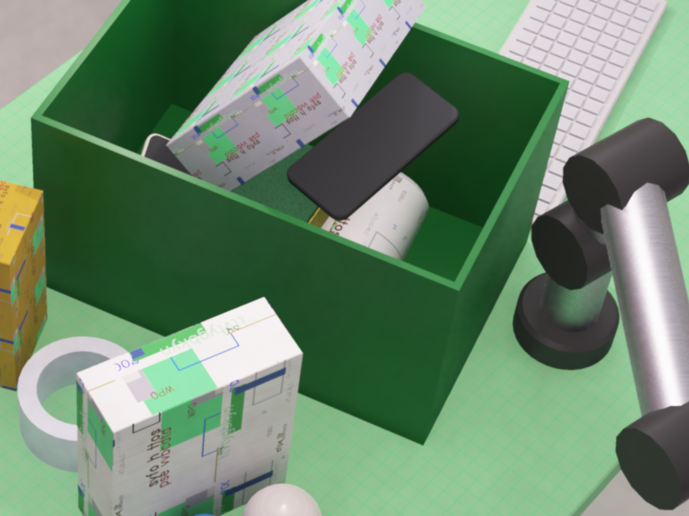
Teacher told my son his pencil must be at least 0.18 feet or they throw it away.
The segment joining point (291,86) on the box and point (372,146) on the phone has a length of 0.5 feet.
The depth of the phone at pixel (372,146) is 5.6 feet.
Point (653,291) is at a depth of 5.1 feet.
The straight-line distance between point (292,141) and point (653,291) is 1 foot.
